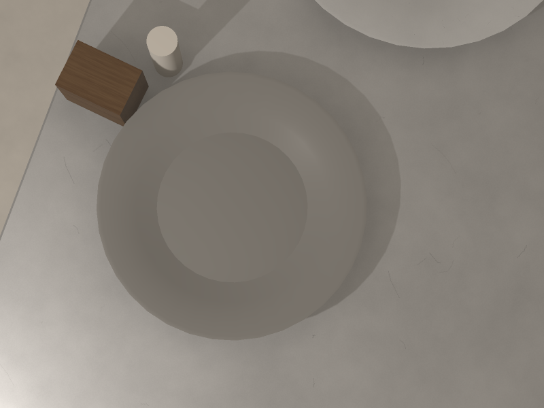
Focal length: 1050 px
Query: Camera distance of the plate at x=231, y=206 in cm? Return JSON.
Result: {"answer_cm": 83}
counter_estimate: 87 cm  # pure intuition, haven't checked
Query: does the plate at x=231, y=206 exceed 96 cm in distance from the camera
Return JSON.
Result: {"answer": false}
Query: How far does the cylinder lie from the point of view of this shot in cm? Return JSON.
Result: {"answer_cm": 78}
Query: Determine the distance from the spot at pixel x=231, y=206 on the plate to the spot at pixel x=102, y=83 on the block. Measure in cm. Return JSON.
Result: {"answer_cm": 14}
